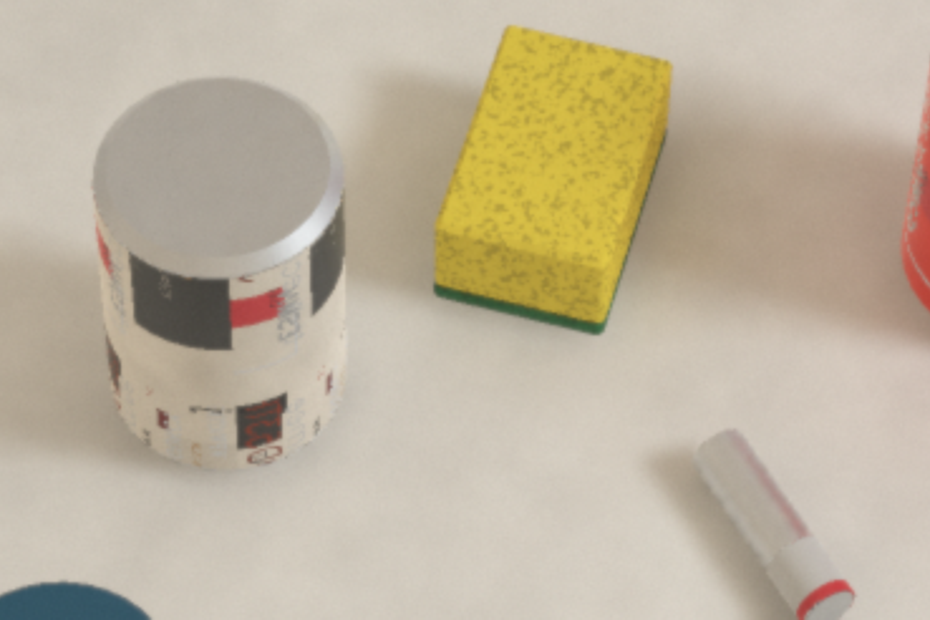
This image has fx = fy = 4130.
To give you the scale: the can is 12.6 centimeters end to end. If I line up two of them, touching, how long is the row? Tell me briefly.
It works out to 25.2 centimeters.
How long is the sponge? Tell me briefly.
It's 9.2 centimeters long.
